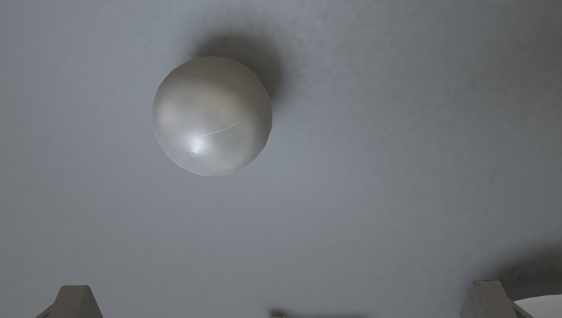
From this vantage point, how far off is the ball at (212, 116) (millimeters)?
141mm
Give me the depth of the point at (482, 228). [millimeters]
203mm
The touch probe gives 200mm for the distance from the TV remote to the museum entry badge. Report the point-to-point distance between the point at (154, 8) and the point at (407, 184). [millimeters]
124mm
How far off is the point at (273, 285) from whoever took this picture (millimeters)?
265mm
